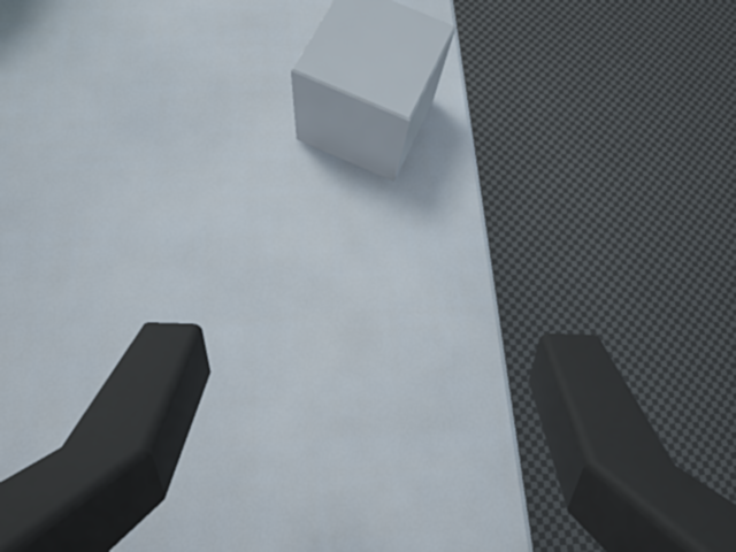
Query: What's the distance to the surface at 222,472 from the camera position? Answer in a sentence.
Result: The distance from the camera to the surface at 222,472 is 0.165 metres.
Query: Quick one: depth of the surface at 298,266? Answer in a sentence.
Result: Relative to the camera, the surface at 298,266 sits at a depth of 0.187 metres.
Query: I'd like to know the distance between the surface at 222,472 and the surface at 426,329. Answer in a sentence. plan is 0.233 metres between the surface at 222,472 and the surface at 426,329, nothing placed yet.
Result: Measured point to point, the surface at 222,472 and the surface at 426,329 are 0.077 metres apart.
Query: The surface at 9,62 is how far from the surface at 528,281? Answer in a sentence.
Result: A straight line from the surface at 528,281 to the surface at 9,62 would be 0.857 metres long.
